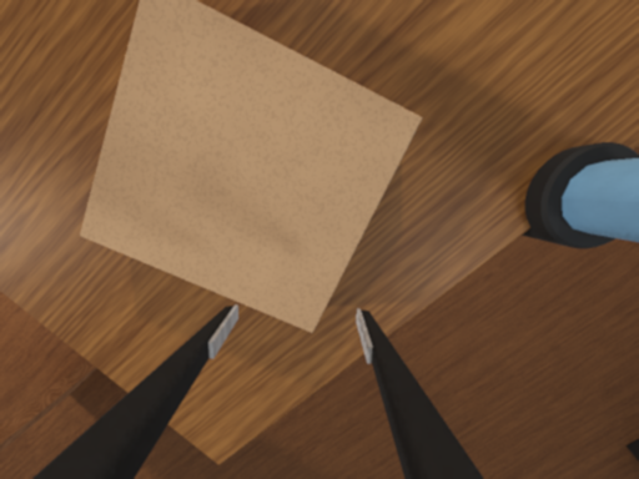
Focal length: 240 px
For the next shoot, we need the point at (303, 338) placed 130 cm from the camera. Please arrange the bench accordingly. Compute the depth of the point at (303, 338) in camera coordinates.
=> 25.9 cm
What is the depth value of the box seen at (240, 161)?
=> 17.7 cm
